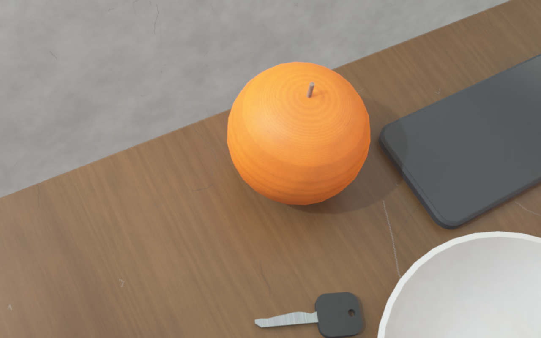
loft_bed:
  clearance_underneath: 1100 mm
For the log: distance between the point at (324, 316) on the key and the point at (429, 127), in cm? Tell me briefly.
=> approx 13.5 cm
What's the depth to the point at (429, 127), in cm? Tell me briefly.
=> About 40.7 cm.
